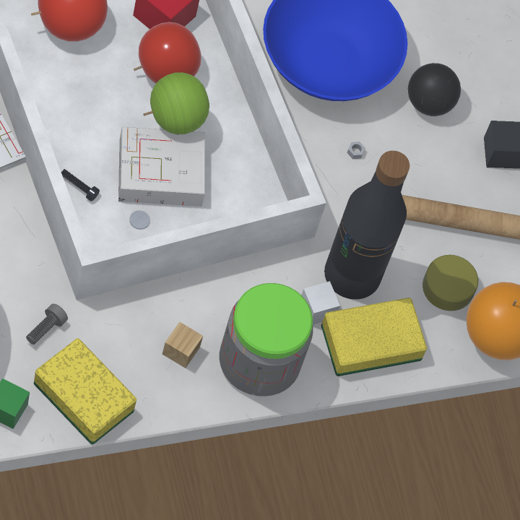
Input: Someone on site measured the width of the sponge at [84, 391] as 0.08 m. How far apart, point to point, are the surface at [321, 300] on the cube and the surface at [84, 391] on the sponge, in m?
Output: About 0.34 m.
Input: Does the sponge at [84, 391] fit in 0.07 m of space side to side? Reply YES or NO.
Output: NO.
